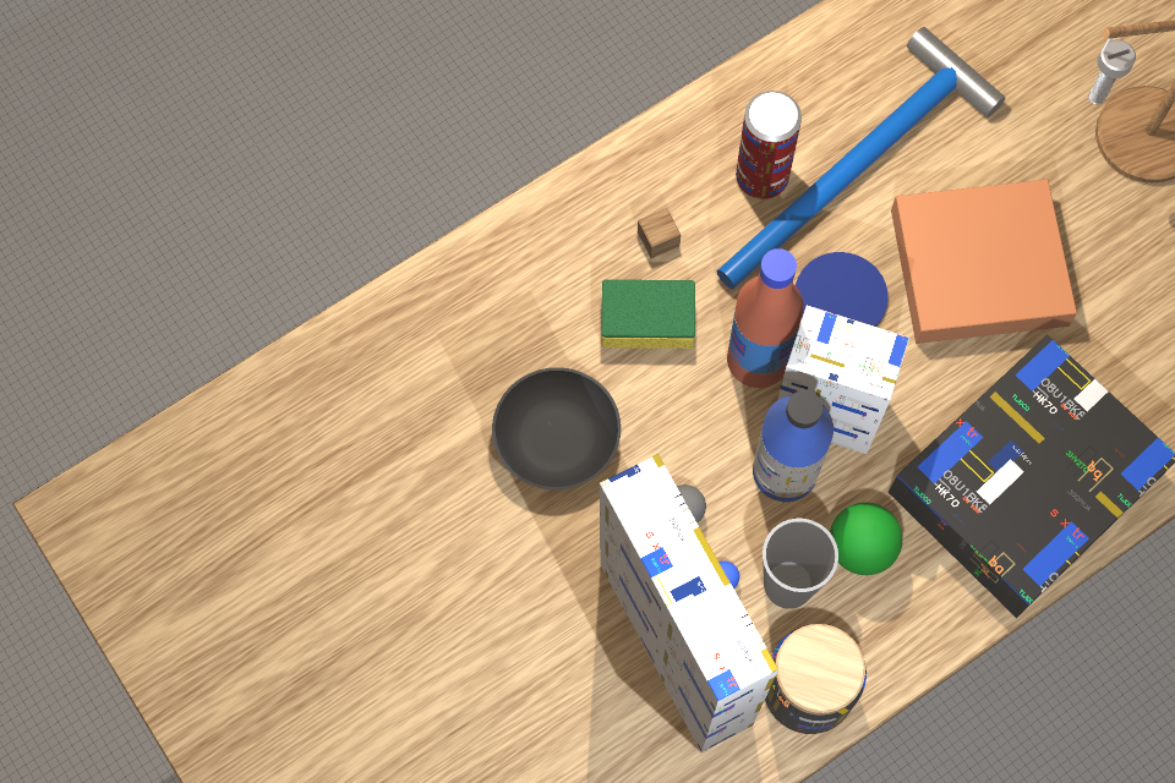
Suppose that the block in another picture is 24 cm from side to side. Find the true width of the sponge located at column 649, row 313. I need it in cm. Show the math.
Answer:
Distance from the camera ≈ 181.1 cm
Edges: (602, 313), (694, 314)
Apparent span = sqrt((694 - 602)^2 + (314 - 313)^2) = 92 px
Focal length ≈ 1910 px
Actual span = distance from the camera * apparent span / focal length = 181.1 * 92 / 1910 = 8.7 cm
